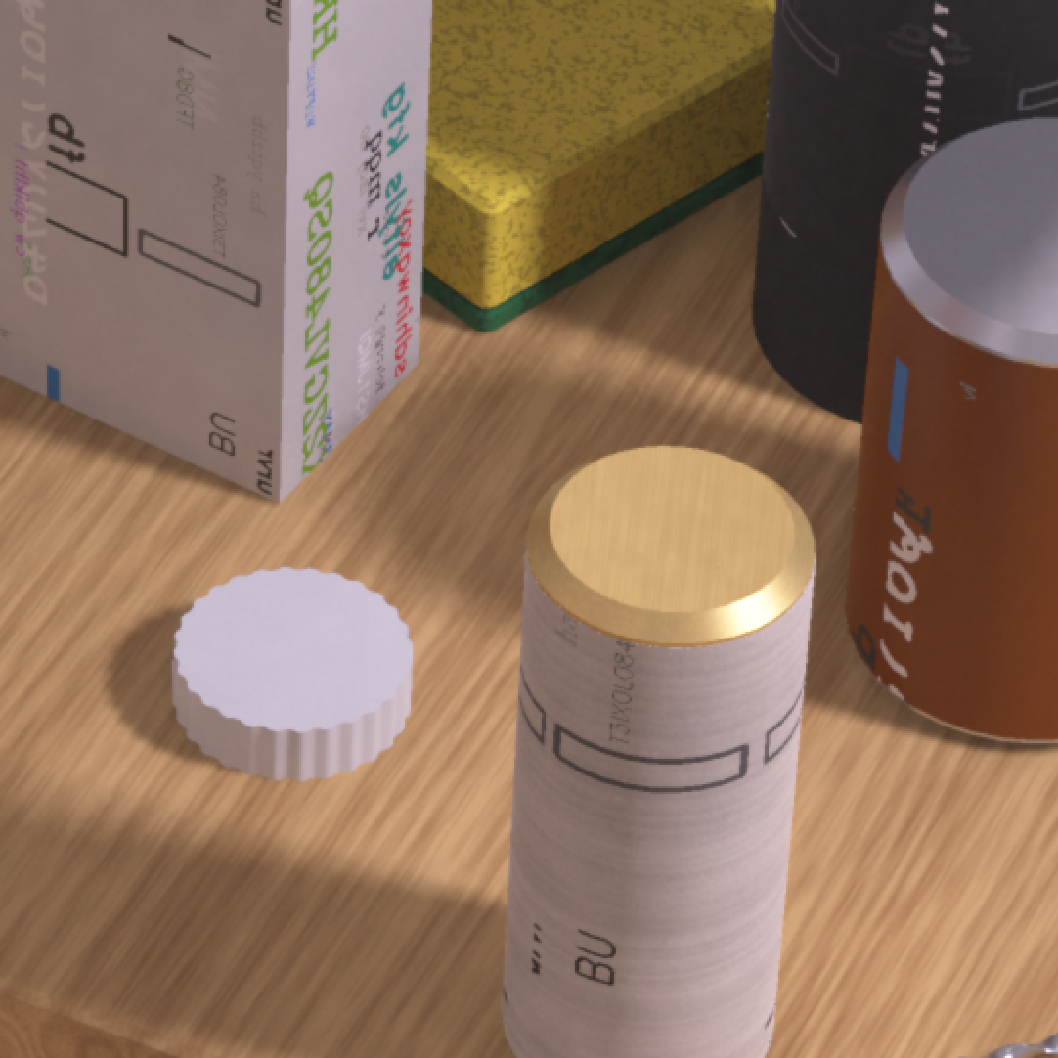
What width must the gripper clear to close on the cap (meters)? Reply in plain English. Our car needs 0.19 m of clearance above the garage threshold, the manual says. The cap: about 0.05 m.
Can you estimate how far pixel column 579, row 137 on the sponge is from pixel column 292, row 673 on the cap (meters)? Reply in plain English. It comes to 0.16 m.
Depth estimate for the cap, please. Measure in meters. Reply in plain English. 1.55 m.
